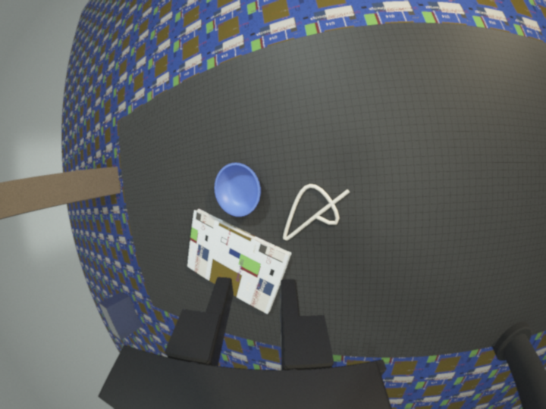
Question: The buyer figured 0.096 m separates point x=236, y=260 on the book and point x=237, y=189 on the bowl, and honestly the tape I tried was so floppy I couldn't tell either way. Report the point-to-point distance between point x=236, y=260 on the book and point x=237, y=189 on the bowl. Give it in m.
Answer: 0.123

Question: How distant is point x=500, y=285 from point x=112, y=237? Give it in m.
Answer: 2.824

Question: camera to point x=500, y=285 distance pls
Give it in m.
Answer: 0.206

